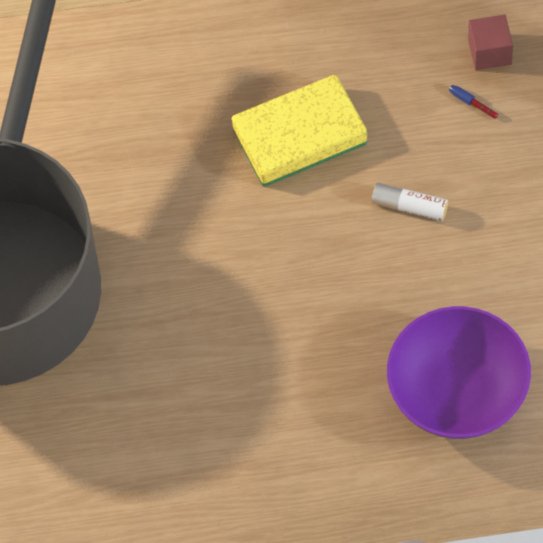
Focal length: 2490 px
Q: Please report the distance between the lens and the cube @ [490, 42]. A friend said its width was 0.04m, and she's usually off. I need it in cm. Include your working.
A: Real span ≈ 4.1 cm
Opposite edges: (469, 45), (510, 39)
Span in pixels = √((510 − 469)² + (45 − 39)²) = 41 px
Distance = focal length × real span ÷ span in pixels = 2490 × 4.1 ÷ 41 = 249.0 cm
